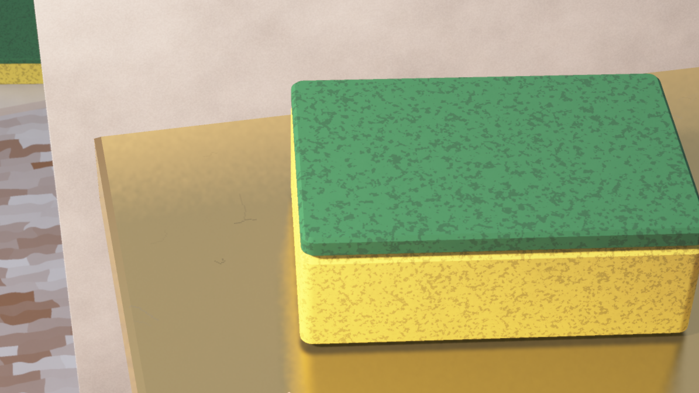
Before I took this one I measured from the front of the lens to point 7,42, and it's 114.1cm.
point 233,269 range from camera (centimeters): 33.9
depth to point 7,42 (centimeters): 114.1
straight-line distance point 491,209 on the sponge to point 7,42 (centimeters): 87.3
